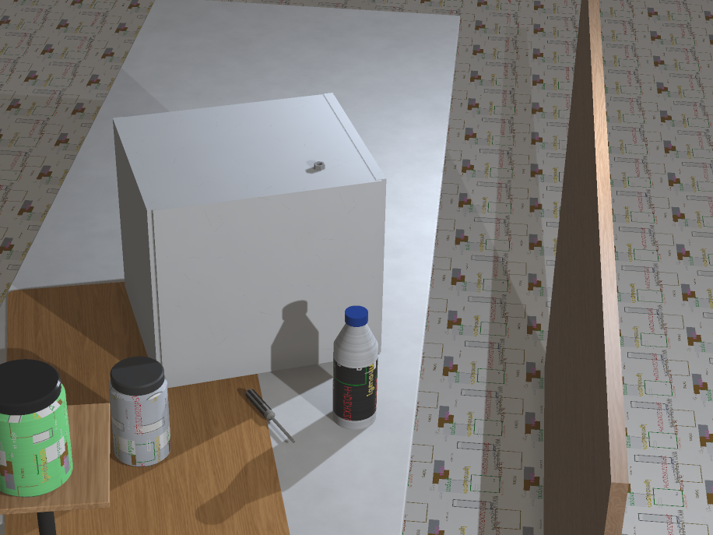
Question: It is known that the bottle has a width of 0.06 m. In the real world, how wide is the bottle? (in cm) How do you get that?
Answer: Physical size = 6.0 cm (your figure)
No estimate is needed, so the answer is 6.0 cm.
